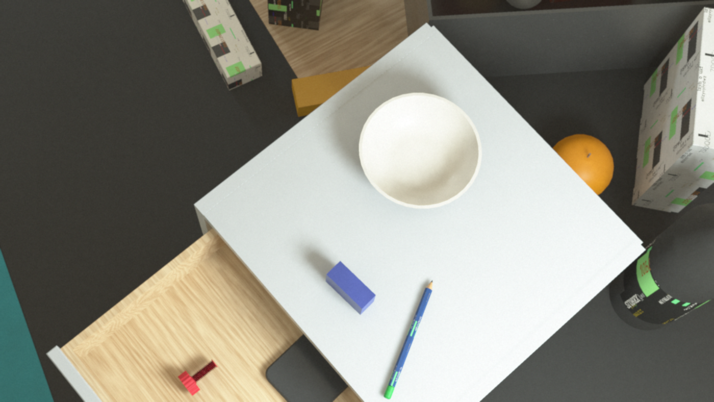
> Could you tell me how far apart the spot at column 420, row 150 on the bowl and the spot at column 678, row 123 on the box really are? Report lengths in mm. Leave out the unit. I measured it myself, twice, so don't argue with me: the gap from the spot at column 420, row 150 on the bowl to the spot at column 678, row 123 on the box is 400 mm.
400
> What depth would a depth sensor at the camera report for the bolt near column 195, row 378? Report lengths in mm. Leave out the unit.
1259
